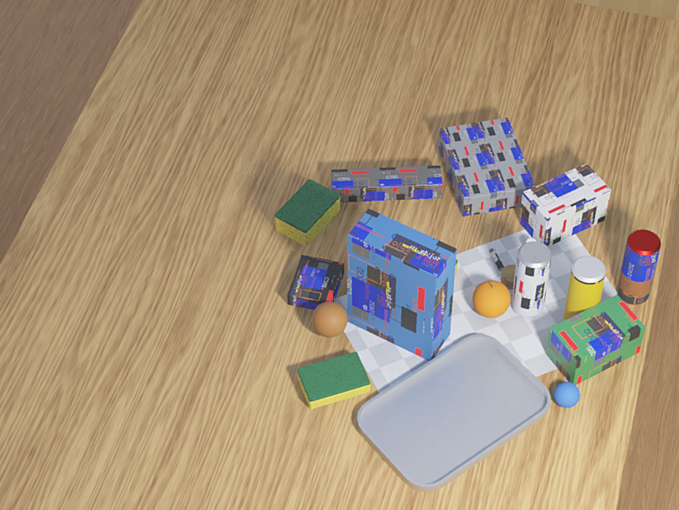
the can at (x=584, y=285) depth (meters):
2.44
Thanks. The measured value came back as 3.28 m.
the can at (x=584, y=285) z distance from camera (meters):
3.28
